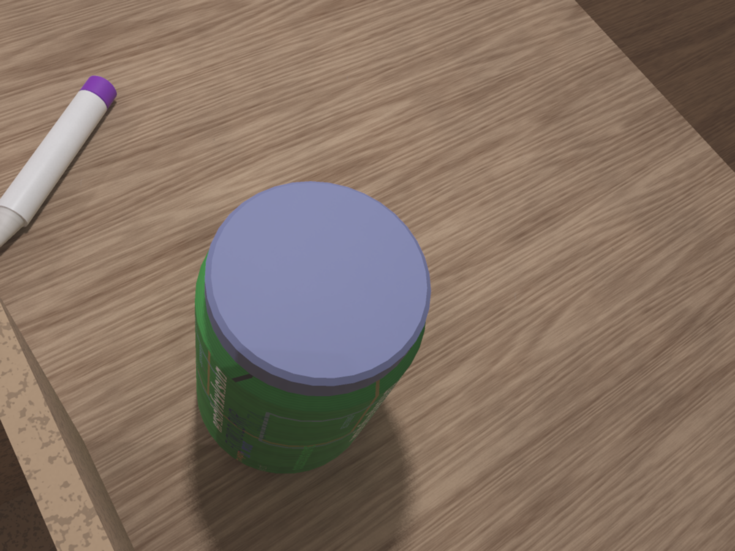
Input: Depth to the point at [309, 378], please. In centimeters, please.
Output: 23.1 cm
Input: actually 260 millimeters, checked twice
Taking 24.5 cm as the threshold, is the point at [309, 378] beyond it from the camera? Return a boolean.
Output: True
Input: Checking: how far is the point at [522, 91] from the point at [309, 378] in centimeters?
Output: 36.3 cm
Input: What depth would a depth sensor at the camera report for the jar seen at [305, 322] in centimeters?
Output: 26.9 cm
